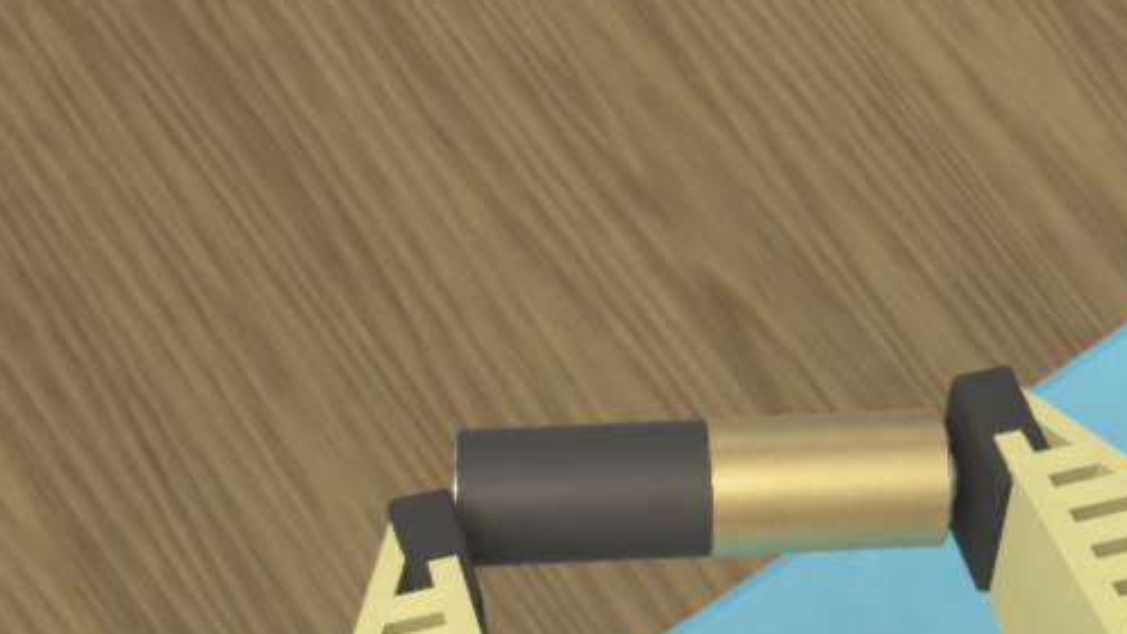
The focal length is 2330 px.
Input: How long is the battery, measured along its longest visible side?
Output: 50 mm.
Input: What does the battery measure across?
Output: 14 mm.
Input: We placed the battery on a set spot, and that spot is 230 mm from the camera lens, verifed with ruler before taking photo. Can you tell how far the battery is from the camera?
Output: 230 mm.
